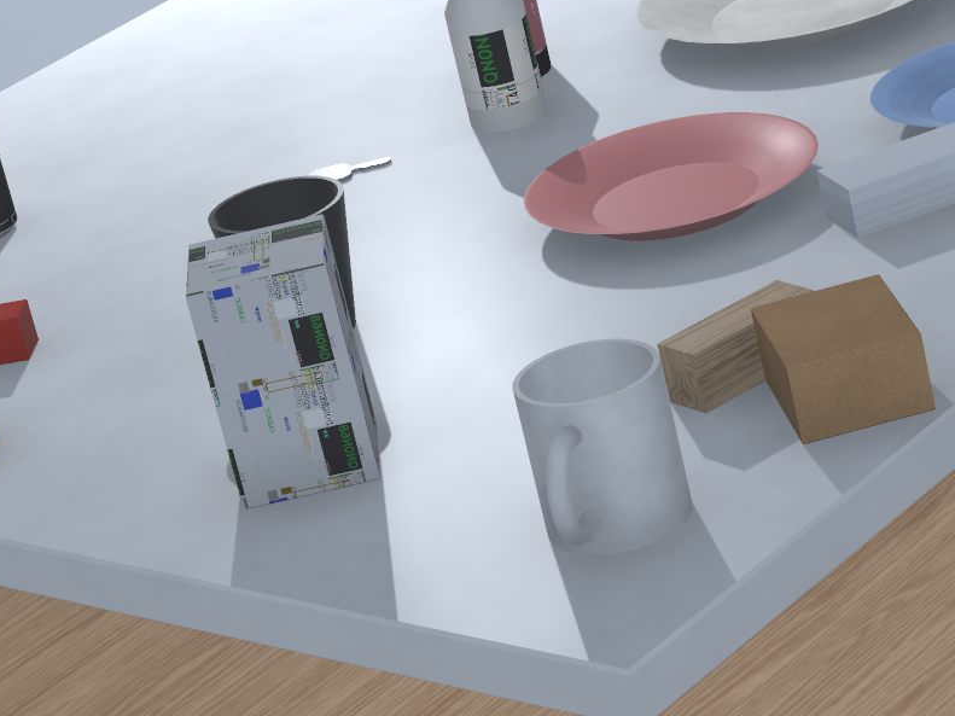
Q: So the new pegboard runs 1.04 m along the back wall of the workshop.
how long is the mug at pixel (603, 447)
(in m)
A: 0.1 m
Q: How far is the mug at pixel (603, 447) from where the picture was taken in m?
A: 1.67 m
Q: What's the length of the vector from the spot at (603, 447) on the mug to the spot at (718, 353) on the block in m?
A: 0.15 m
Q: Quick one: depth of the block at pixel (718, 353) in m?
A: 1.81 m
